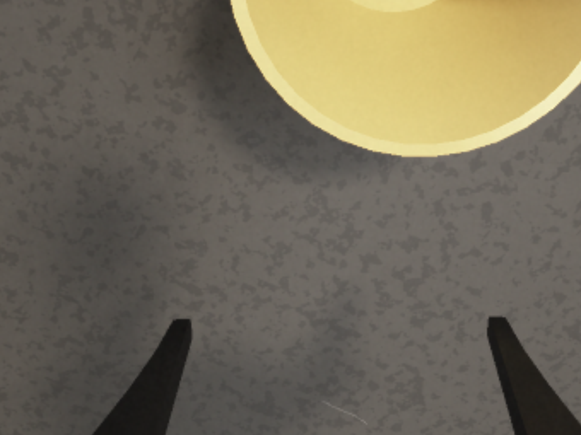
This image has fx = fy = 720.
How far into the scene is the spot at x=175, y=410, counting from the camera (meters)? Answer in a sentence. The camera is 0.31 meters from the spot at x=175, y=410.
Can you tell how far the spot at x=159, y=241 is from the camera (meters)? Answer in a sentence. I'd say 0.27 meters.
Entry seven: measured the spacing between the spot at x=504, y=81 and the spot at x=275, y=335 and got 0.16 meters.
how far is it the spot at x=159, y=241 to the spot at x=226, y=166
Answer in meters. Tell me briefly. Straight line: 0.041 meters.
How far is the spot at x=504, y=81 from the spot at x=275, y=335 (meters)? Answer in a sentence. It comes to 0.16 meters.
